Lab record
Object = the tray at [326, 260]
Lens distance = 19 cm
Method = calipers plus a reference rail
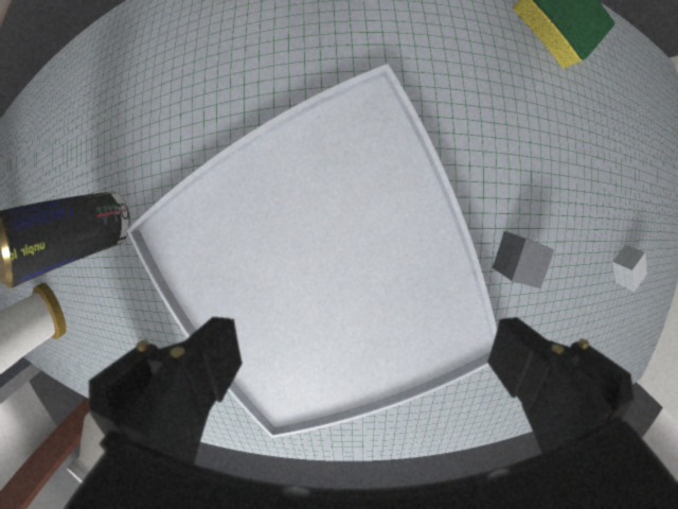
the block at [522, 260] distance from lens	15 cm
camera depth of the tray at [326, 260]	19 cm
